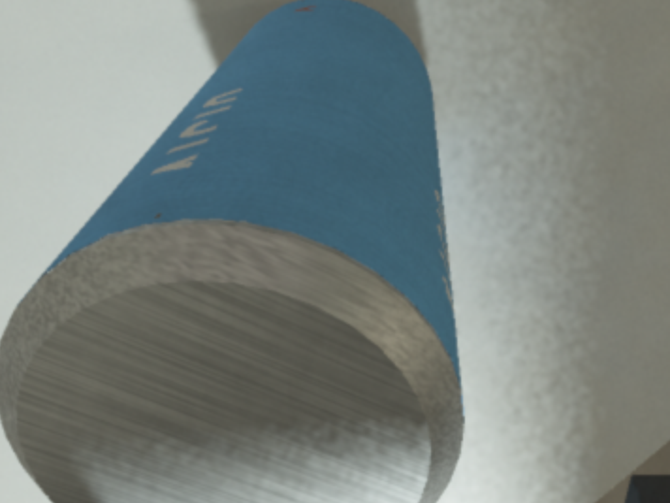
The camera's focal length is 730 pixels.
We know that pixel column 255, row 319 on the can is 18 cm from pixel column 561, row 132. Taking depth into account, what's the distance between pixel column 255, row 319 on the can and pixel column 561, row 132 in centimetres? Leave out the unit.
18

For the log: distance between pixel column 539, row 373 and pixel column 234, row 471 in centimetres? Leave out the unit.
21

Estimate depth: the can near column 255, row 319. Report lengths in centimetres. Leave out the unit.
8.9

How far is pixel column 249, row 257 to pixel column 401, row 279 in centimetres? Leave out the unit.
2

